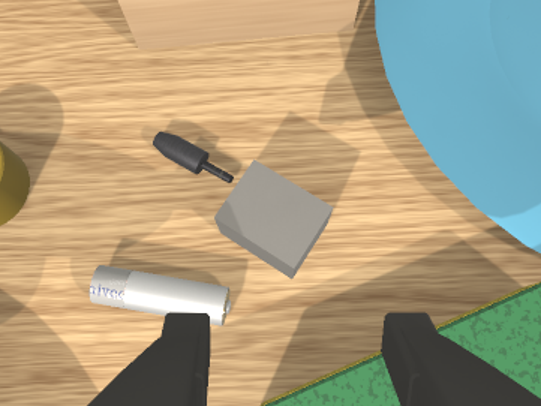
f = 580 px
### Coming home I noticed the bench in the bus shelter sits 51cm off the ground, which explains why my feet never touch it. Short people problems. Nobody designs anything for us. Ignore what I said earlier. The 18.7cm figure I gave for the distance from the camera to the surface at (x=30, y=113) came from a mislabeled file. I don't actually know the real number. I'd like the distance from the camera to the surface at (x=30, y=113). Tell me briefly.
In camera coordinates, the surface at (x=30, y=113) has a depth of 24.2cm.

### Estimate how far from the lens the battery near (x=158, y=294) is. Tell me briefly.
Measured from the camera, the battery near (x=158, y=294) is 20.7cm away.

